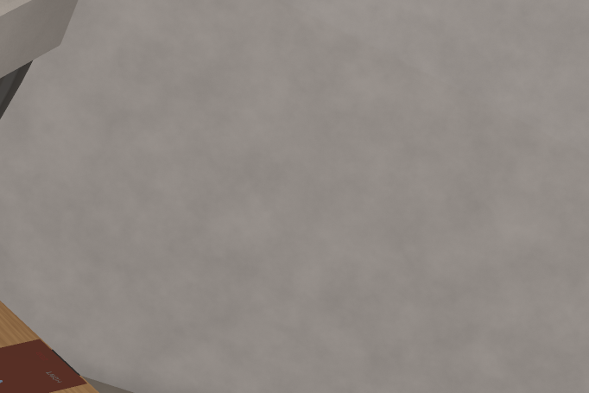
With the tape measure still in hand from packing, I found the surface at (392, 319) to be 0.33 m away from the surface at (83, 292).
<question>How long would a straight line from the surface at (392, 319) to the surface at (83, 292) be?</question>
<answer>0.33 m</answer>
